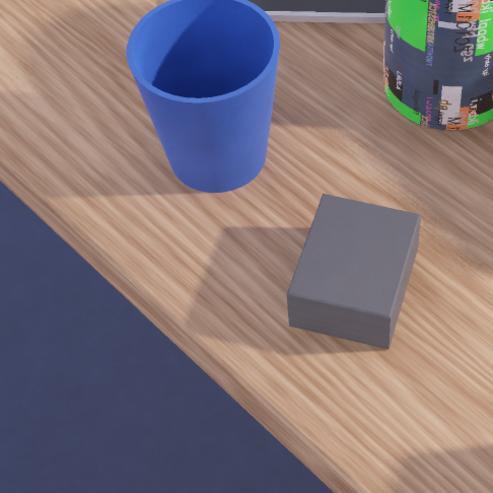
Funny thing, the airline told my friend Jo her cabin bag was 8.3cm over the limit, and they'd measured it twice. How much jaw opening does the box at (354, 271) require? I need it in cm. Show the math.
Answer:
Distance ≈ 58.2 cm
Edges: (300, 256), (407, 283)
Size in the image = √((407 - 300)² + (283 - 256)²) = 110 px
Focal length ≈ 1200 px
Real size = distance · size in the image / focal length = 58.2 · 110 / 1200 = 5.3 cm
